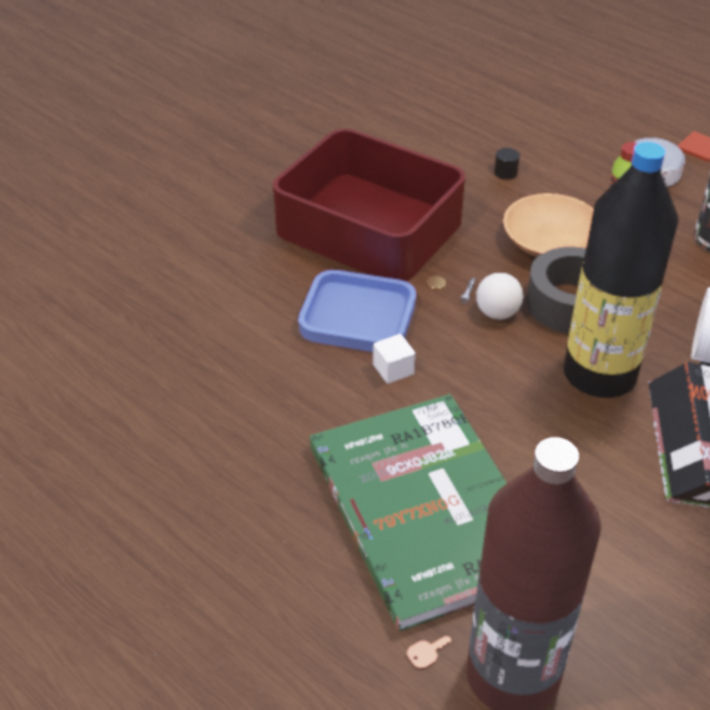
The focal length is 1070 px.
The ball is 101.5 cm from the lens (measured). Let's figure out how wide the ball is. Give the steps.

Distance ≈ 101.5 cm (from the question)
Edges: (477, 296), (521, 296)
Apparent size = 521 - 477 = 44 px
Actual size = distance * apparent size / focal length = 101.5 * 44 / 1070 = 4.2 cm
